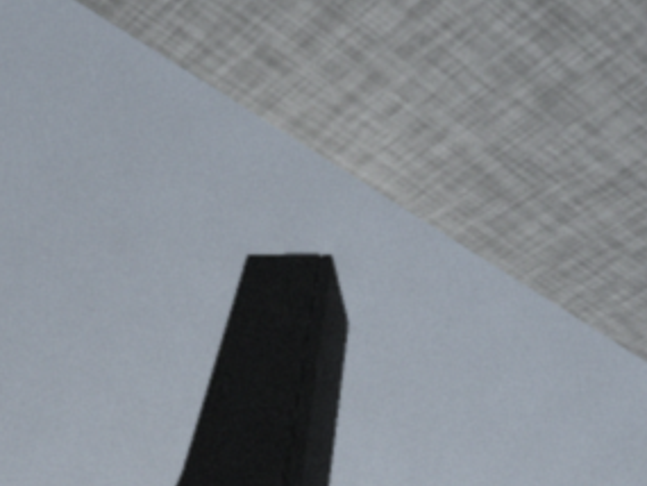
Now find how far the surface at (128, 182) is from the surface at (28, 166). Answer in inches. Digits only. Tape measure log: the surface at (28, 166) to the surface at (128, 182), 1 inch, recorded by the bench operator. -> 1
